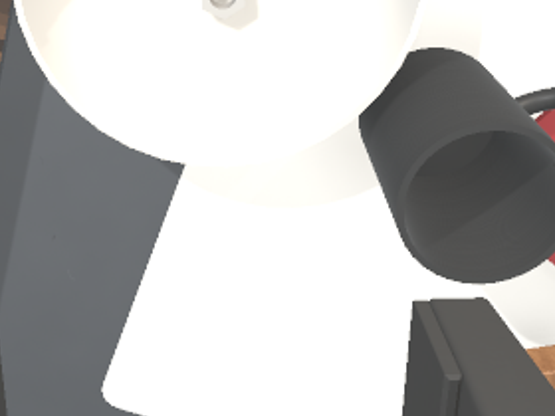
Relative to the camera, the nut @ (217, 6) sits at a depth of 373 millimeters.
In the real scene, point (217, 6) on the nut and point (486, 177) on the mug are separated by 151 millimeters, point to point.
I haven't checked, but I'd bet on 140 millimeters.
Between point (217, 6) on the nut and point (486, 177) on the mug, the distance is 151 millimeters.
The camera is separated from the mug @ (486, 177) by 407 millimeters.
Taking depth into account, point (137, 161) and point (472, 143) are 167 millimeters apart.
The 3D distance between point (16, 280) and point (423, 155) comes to 242 millimeters.
